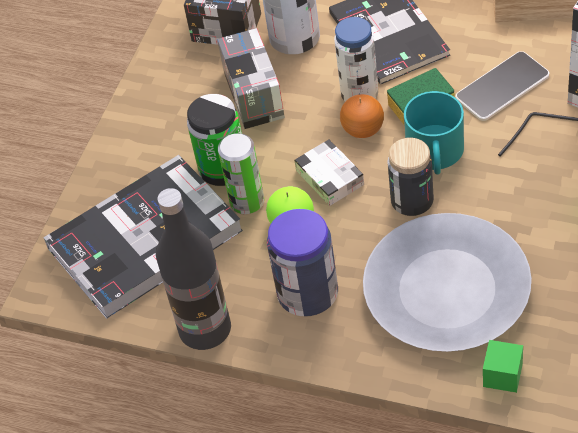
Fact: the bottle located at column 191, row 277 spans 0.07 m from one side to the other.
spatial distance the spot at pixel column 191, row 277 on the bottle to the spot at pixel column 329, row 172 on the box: 0.35 m
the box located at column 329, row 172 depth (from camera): 2.16 m
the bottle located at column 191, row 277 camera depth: 1.89 m
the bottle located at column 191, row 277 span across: 0.07 m
